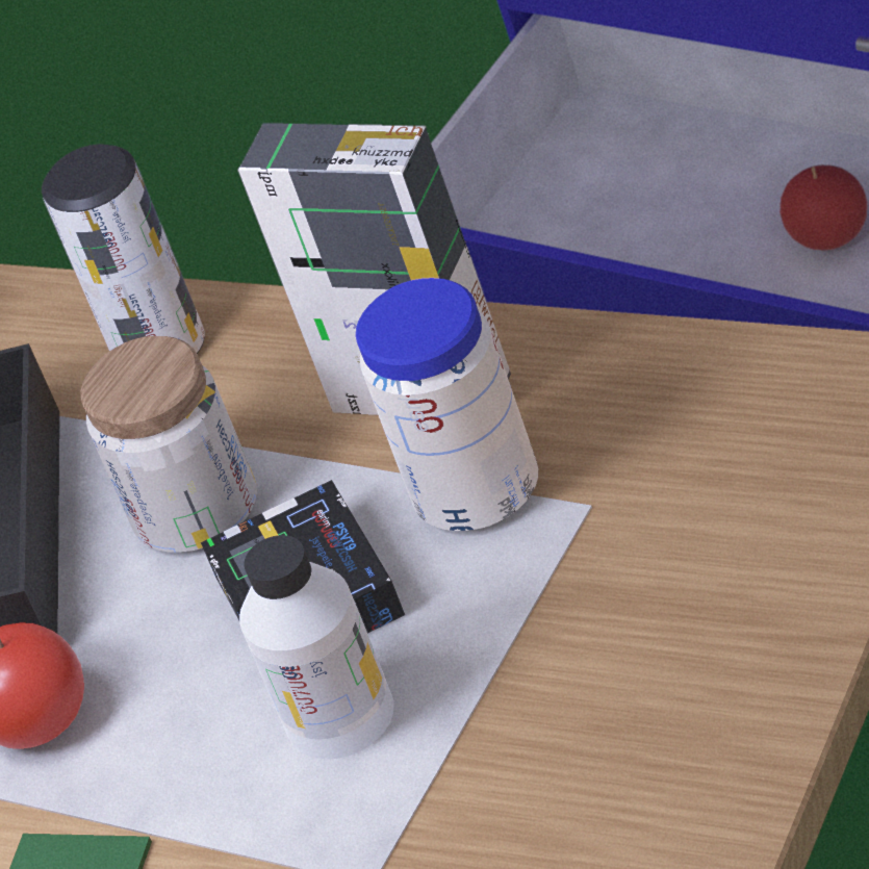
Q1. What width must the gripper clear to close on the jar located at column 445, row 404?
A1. ~0.07 m

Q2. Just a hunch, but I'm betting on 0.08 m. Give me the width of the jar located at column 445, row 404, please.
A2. ~0.07 m

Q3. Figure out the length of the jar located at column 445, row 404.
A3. ~0.13 m

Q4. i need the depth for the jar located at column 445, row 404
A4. ~2 m

